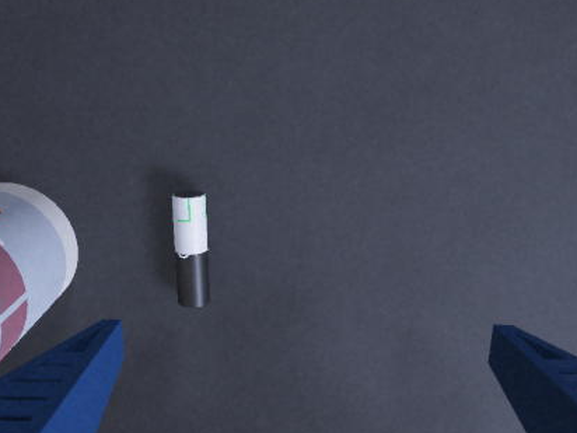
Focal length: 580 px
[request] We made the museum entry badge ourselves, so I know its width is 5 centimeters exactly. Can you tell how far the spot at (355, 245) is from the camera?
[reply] 26.3 centimeters
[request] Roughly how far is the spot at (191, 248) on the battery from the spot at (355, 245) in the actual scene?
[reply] 7.3 centimeters
